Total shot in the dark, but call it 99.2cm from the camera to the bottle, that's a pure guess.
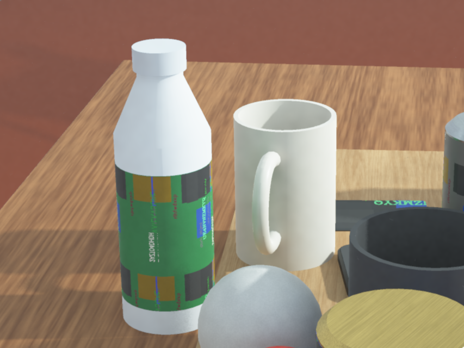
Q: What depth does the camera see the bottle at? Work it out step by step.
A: True size ~ 17.0 cm
Edge pixels: (159, 38), (168, 333)
Apparent size = sqrt((168 - 159)**2 + (333 - 38)**2) = 295 px
Focal length ~ 1300 px
Depth = focal length * true size / apparent size = 1300 * 17.0 / 295 = 74.9 cm
